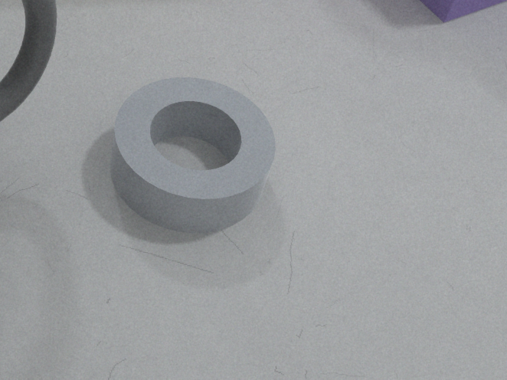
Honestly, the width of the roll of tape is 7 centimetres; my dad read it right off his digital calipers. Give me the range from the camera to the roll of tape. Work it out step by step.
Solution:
Real size = 7.0 cm (given)
Edge pixels: (112, 144), (270, 166)
Size in pixels = √((270 - 112)² + (166 - 144)²) = 160 px
Focal length ≈ 870 px
Distance = focal length × real size / size in pixels = 870 × 7.0 / 160 = 38.1 cm
